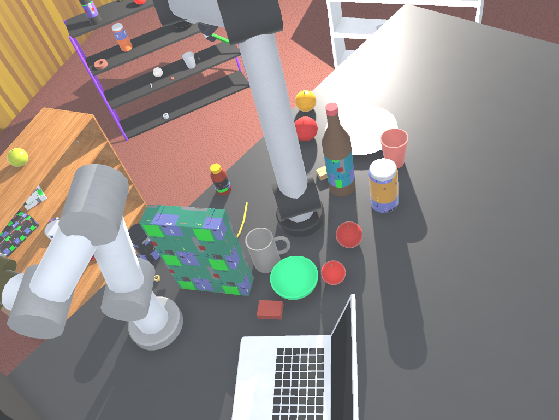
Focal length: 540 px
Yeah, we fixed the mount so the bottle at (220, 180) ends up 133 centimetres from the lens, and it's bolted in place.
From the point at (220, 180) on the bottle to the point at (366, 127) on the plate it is 41.6 centimetres.
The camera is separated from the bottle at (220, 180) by 133 centimetres.
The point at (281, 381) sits 103.3 centimetres from the camera.
